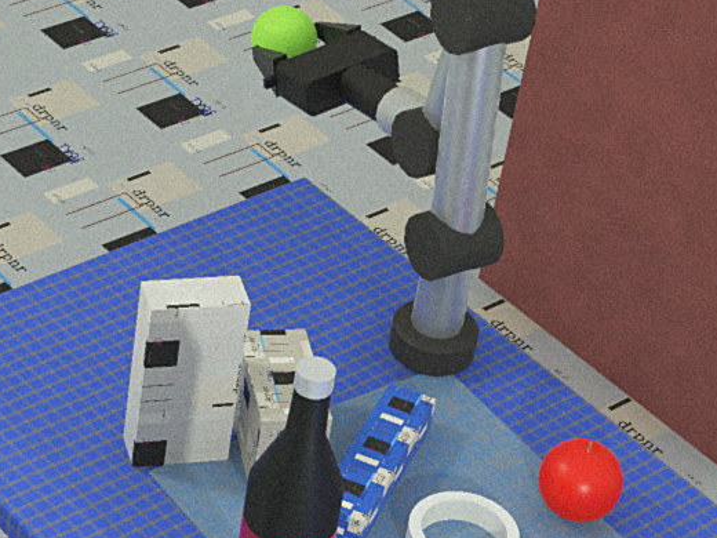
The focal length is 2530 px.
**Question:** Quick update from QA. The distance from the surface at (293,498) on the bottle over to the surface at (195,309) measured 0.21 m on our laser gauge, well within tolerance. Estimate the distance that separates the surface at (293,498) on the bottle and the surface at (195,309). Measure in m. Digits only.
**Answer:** 0.21

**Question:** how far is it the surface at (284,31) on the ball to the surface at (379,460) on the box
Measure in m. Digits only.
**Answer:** 0.4

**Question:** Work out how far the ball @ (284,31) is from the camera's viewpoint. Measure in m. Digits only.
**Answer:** 2.01

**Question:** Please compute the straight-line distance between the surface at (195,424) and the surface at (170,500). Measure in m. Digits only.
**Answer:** 0.06

